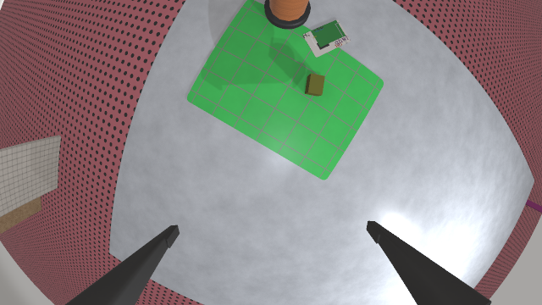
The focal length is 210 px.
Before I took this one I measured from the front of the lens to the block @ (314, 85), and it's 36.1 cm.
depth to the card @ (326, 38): 37.8 cm
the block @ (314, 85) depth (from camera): 36.1 cm
